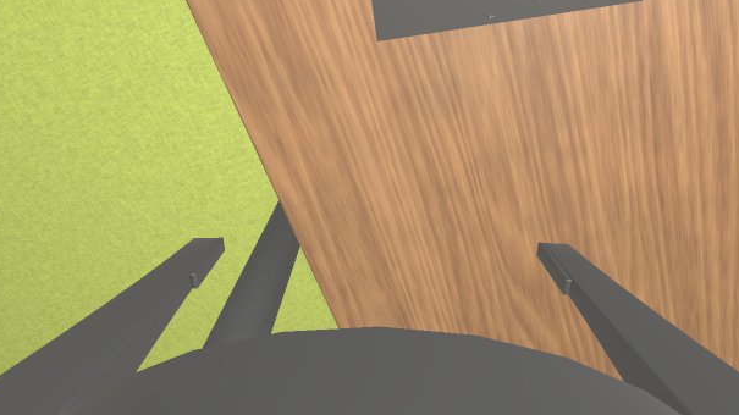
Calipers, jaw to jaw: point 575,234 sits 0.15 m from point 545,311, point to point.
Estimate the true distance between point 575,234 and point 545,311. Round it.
0.15 m
